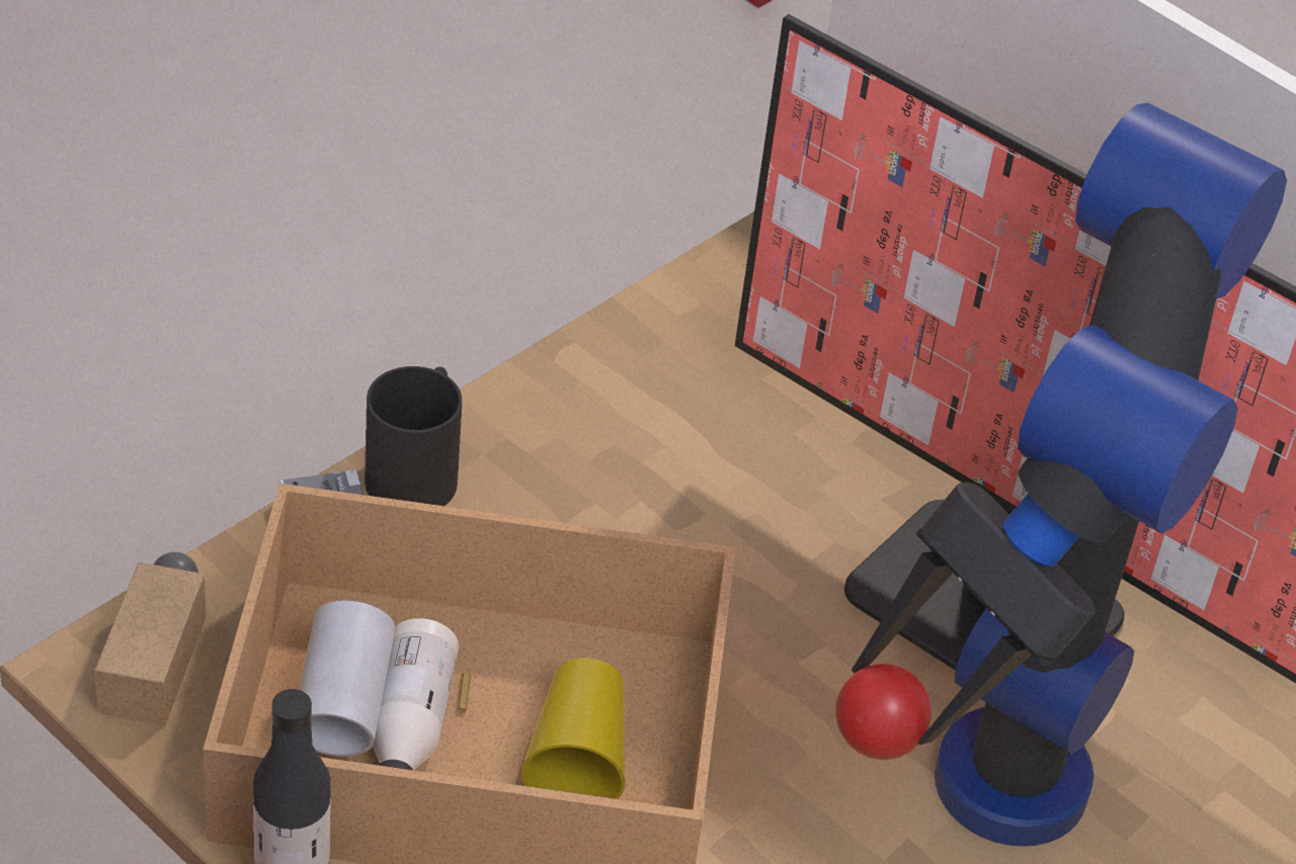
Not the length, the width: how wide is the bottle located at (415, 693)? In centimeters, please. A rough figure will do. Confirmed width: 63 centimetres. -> I think there's been a mix-up: it looks like 5 centimetres, not 63 centimetres.
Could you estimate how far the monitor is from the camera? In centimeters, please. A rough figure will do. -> 242 centimetres
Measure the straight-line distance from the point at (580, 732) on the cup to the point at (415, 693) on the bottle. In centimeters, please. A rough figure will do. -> 15 centimetres
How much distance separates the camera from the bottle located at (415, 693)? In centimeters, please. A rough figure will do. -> 239 centimetres
